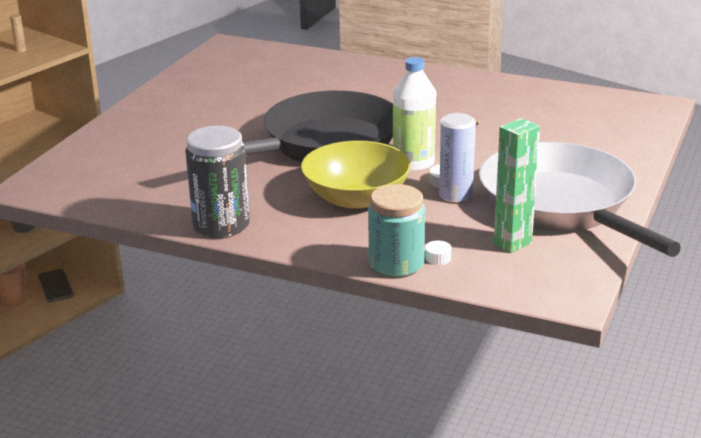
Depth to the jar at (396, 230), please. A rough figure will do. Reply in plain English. About 5 feet.
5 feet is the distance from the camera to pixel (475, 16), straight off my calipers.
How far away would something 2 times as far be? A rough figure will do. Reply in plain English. Going by the figure you gave, it's 10 feet.
